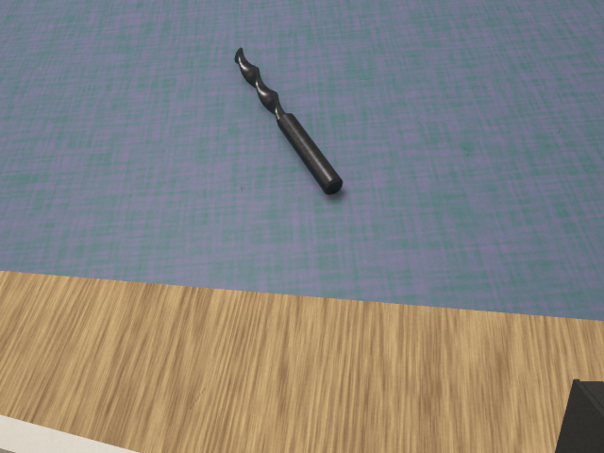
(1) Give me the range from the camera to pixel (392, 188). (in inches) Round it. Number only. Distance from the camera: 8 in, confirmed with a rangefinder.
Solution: 8
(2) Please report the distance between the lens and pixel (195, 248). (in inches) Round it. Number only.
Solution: 8
